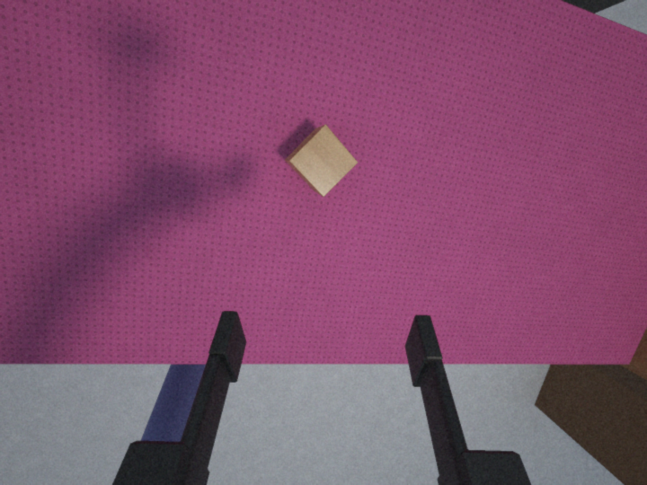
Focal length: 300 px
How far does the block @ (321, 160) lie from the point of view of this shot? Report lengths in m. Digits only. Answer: 0.337
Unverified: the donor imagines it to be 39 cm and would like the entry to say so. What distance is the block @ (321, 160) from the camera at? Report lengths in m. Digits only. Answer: 0.337
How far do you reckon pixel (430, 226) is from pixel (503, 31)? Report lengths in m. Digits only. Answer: 0.271
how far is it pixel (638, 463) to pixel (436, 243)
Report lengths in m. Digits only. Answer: 1.941
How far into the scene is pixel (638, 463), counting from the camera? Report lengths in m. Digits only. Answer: 1.432
